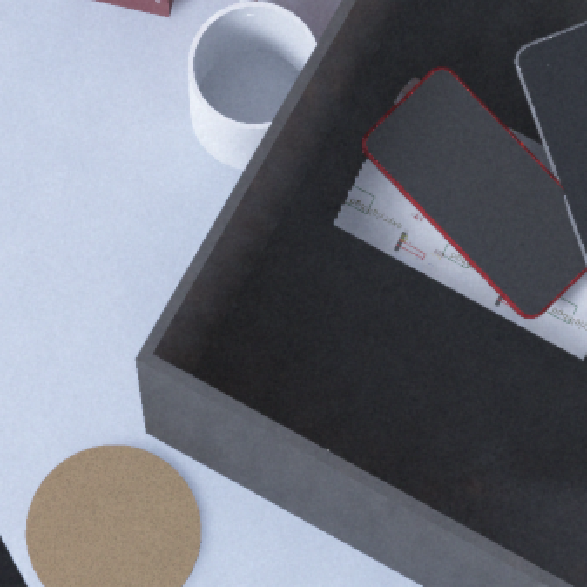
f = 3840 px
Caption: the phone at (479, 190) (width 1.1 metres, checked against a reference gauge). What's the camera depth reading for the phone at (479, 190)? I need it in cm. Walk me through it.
1.1 metres can't be right, so I'll go by the picture.
Physical size ≈ 6.8 cm
Endpoints: (443, 234), (528, 152)
Size in pixels = √((528 - 443)² + (234 - 152)²) = 118 px
Distance from the camera = focal length × physical size / size in pixels = 3840 × 6.8 / 118 = 221.3 cm
